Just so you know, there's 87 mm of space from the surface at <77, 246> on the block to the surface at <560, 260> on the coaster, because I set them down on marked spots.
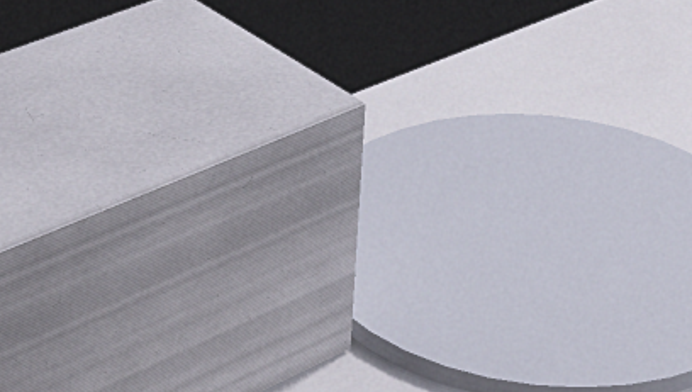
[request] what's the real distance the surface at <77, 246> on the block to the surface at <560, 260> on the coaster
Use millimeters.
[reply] 87 mm.
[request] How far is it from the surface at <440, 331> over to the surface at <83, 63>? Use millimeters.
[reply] Around 61 mm.
